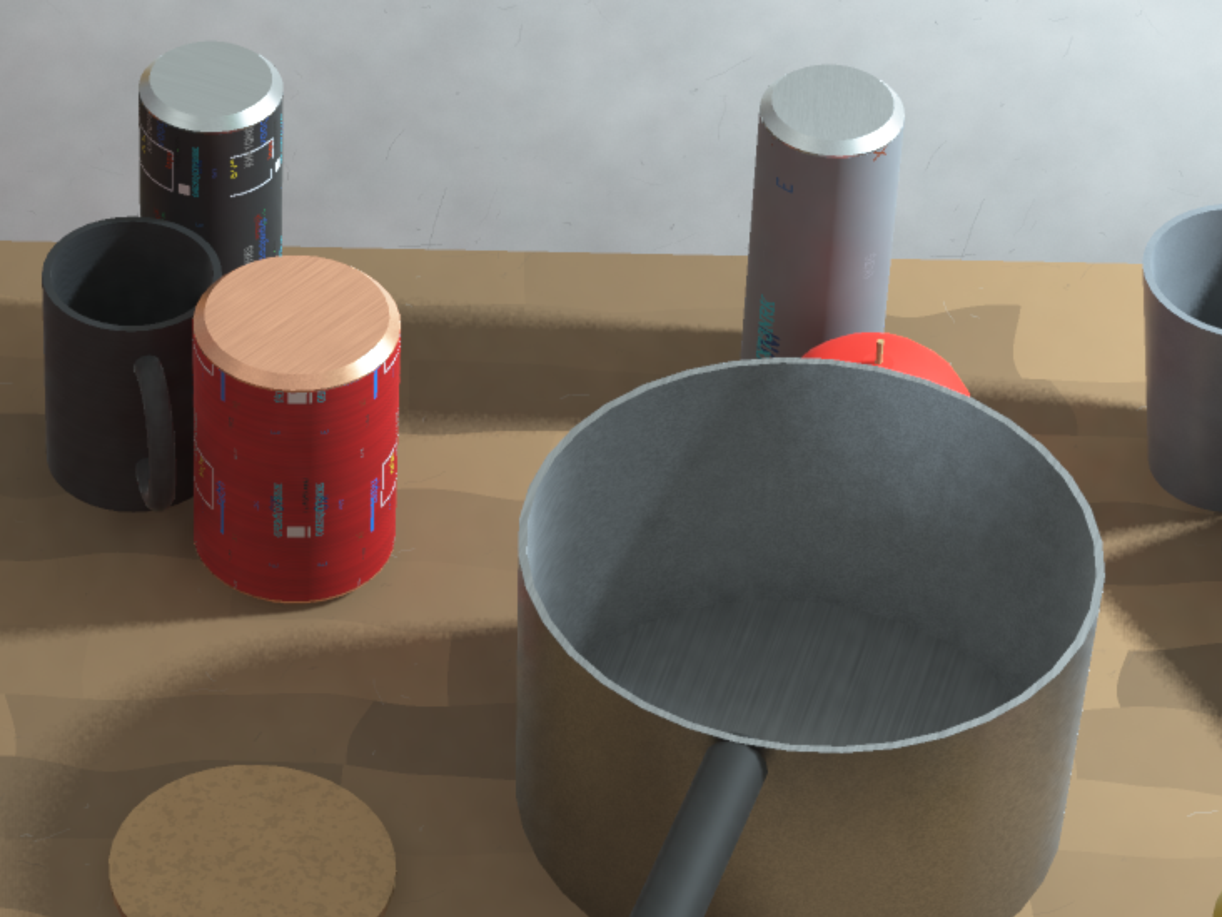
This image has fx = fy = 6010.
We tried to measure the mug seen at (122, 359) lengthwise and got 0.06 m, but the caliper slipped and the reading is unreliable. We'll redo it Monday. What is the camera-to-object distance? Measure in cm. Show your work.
Physical size ≈ 10.8 cm
Edges: (131, 217), (131, 511)
Apparent size = 511 - 217 = 294 px
Depth = focal length · physical size / apparent size = 6010 · 10.8 / 294 = 220.8 cm
